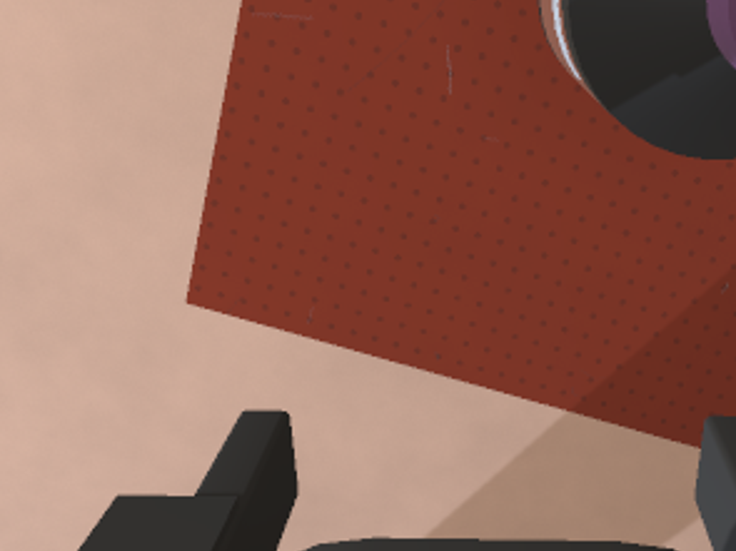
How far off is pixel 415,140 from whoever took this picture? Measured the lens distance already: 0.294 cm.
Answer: That 0.294 cm doesn't fit this picture. I'd estimate 0.294 metres.
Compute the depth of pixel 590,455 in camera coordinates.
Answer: 0.327 metres.
